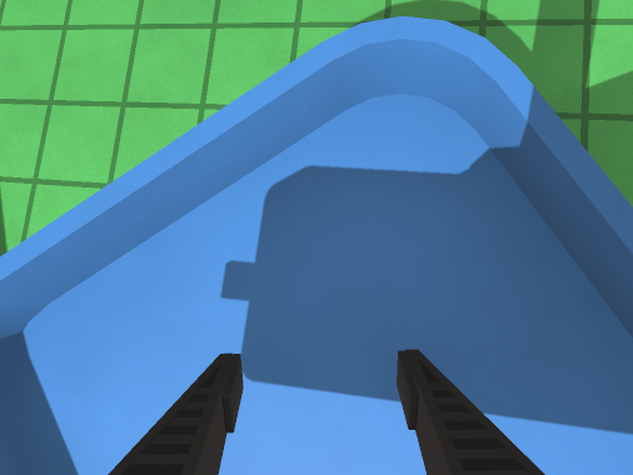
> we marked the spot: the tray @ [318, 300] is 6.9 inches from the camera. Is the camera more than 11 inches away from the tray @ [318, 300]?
no
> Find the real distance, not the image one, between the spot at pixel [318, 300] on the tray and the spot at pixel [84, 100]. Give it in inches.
5.6
